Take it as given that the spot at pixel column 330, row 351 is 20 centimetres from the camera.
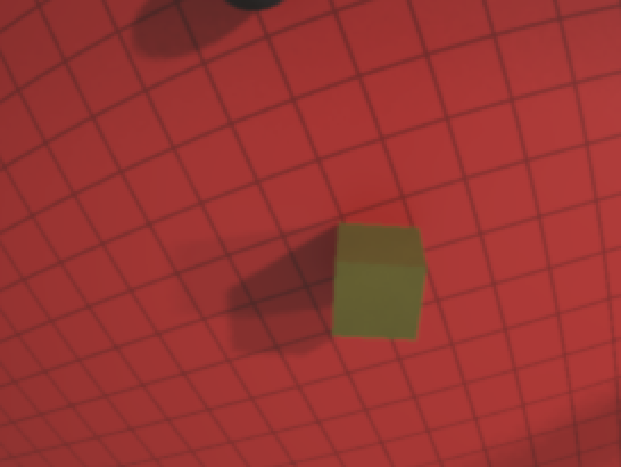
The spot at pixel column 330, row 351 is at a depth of 20 centimetres.
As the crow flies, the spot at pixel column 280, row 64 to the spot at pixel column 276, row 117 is 1.5 centimetres.
